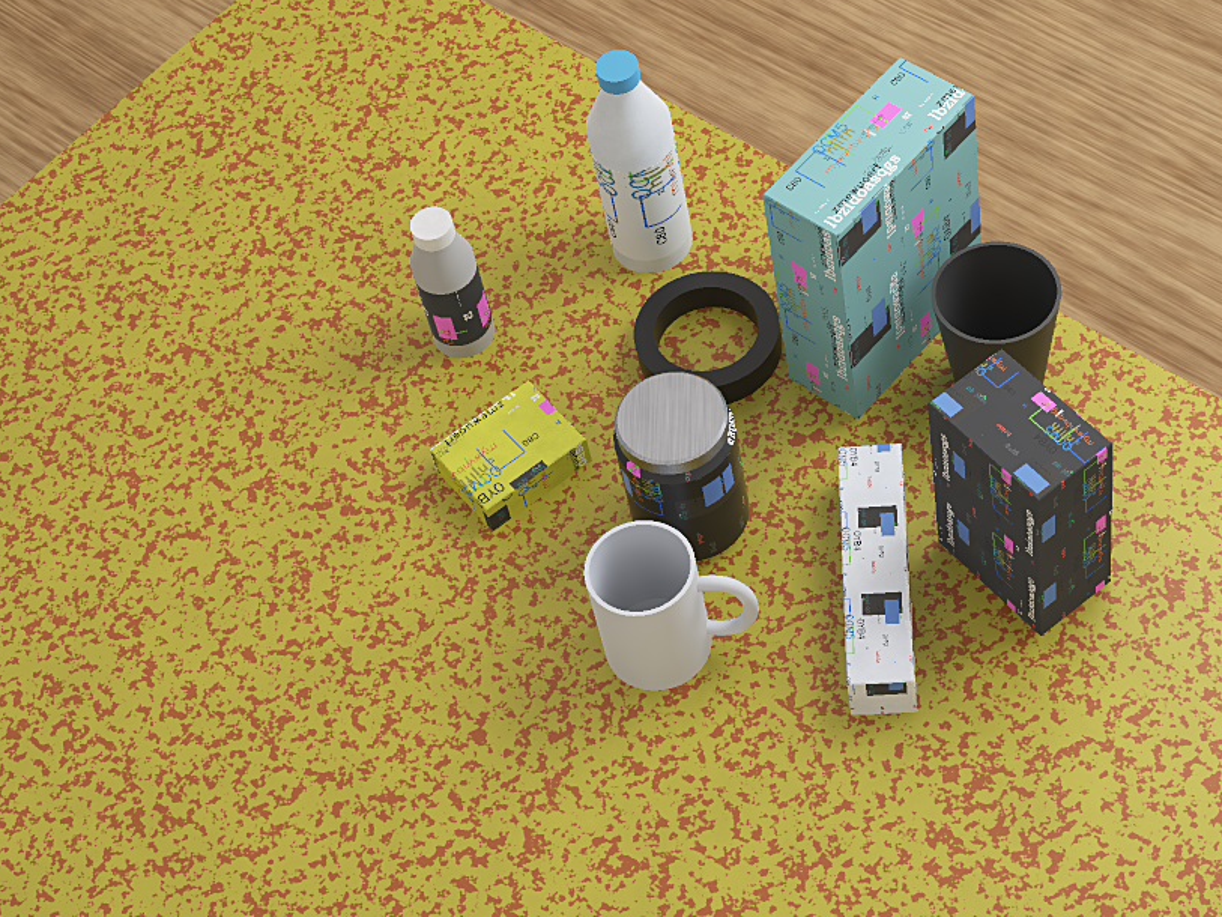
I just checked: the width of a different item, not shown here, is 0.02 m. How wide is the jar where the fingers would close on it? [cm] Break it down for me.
Distance: about 175.6 cm
Edge pixels: (622, 481), (738, 452)
Apparent span = sqrt((738 - 622)^2 + (481 - 452)^2) = 120 px
Focal length: about 2660 px
Actual span = distance * apparent span / focal length = 175.6 * 120 / 2660 = 7.9 cm
